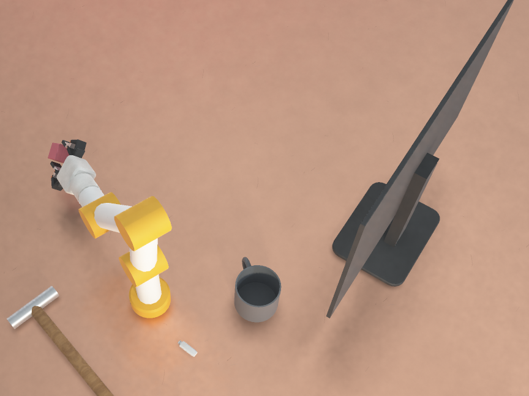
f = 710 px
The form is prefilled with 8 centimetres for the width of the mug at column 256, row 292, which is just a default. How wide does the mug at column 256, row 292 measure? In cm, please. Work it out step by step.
Depth ≈ 146.8 cm
Opposite edges: (235, 286), (279, 297)
Size in pixels = √((279 − 235)² + (297 − 286)²) = 45 px
Real size = depth × size in pixels ÷ focal length = 146.8 × 45 ÷ 710 = 9.3 cm
